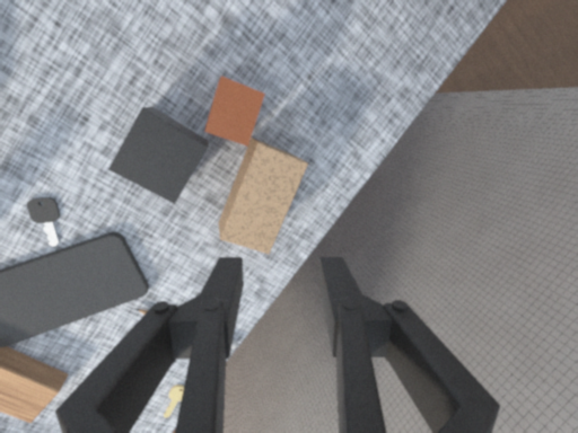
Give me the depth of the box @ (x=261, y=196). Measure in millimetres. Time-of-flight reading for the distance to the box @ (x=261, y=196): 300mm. 300mm
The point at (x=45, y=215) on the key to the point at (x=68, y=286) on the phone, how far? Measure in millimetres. approximately 73mm
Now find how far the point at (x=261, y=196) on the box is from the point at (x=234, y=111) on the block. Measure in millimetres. approximately 77mm
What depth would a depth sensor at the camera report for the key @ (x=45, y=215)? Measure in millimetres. approximately 306mm
